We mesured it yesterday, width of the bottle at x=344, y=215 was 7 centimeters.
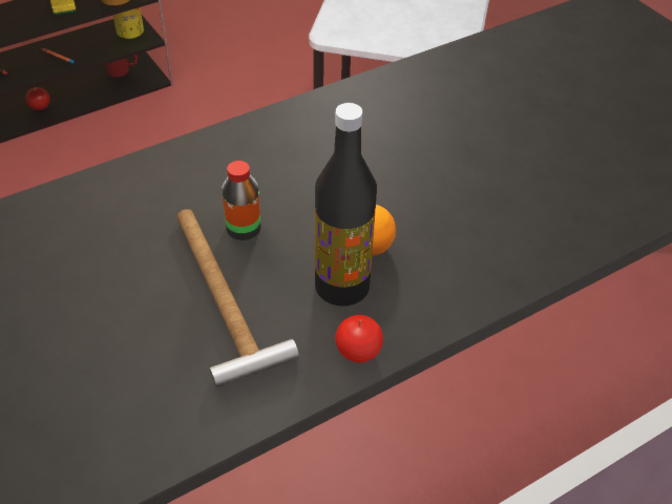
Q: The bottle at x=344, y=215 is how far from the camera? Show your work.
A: Physical size ≈ 7.0 cm (your figure)
Edge pixels: (315, 204), (375, 204)
Size in pixels = 375 - 315 = 60 px
Focal length ≈ 840 px
Depth = focal length · physical size / size in pixels = 840 · 7.0 / 60 = 98.0 cm
